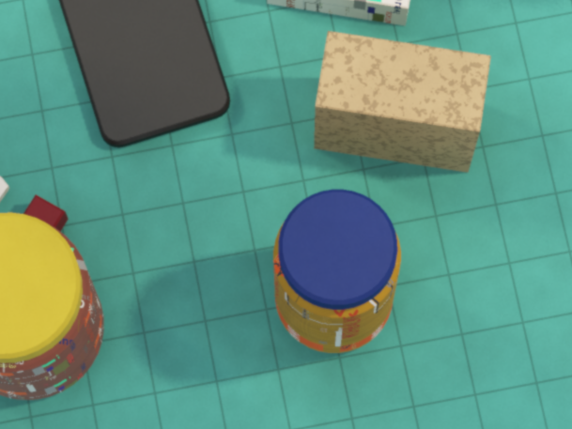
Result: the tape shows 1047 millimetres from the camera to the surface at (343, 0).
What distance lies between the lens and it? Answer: 1047 millimetres
